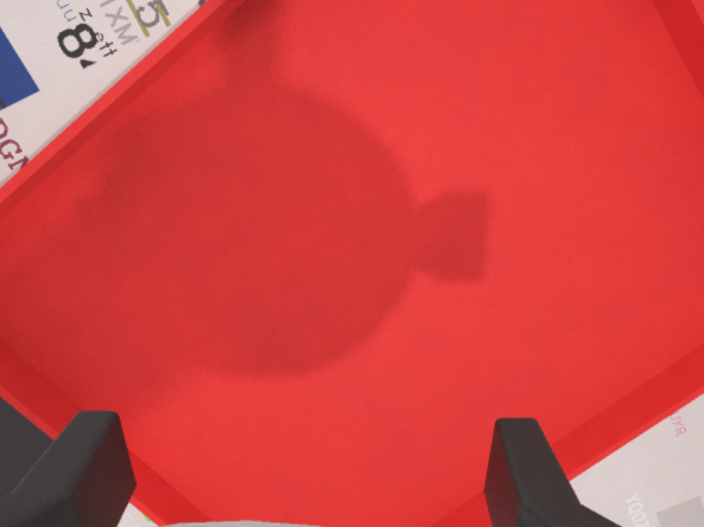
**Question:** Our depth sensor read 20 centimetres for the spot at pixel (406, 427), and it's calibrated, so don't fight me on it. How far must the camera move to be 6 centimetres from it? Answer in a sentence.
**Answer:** It works out to 14 centimetres.

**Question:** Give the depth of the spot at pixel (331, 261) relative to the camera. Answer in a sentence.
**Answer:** It's 17.9 centimetres away.

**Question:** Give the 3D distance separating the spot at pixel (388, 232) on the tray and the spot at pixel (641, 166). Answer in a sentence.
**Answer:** I get 8.6 centimetres.

